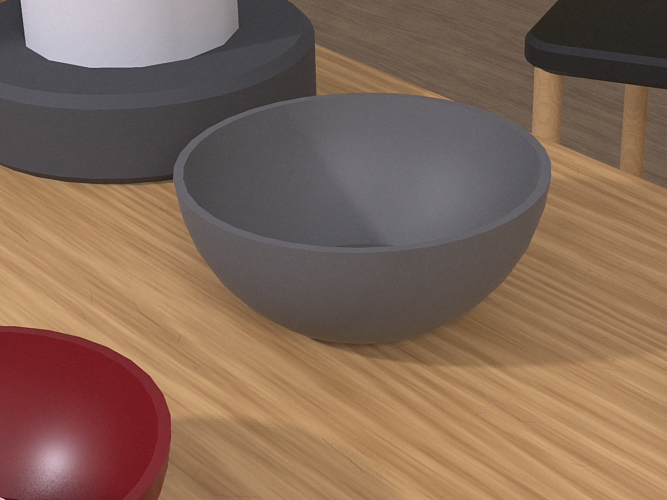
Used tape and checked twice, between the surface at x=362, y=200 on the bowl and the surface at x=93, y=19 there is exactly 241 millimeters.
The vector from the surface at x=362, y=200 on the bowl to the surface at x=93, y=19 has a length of 241 millimeters.
